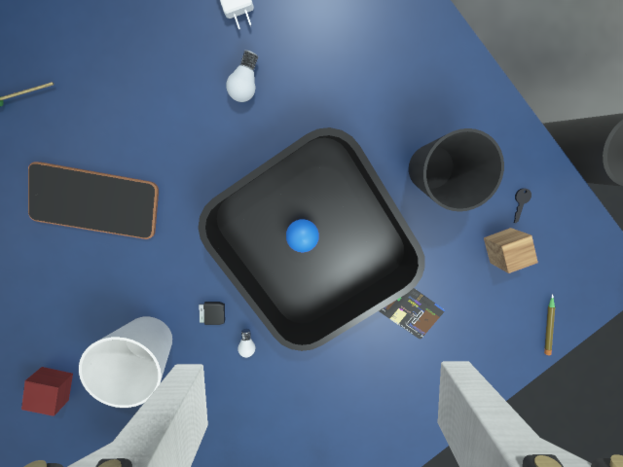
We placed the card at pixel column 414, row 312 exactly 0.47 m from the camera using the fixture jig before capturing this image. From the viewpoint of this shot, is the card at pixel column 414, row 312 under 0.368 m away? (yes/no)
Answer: no
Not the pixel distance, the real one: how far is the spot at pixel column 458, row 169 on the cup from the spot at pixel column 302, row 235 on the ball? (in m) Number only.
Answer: 0.205
